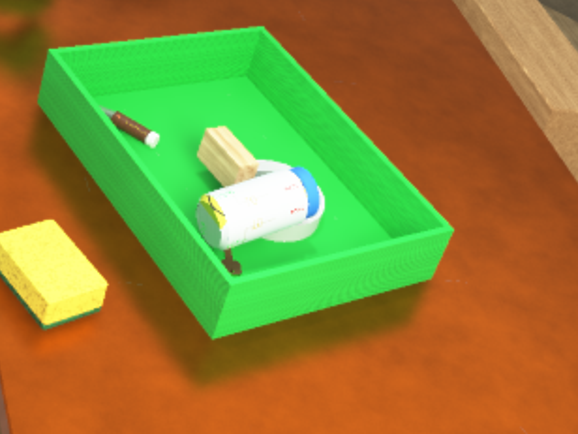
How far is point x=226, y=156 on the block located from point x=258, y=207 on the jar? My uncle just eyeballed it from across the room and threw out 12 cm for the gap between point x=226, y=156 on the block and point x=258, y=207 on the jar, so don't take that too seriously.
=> 10 cm
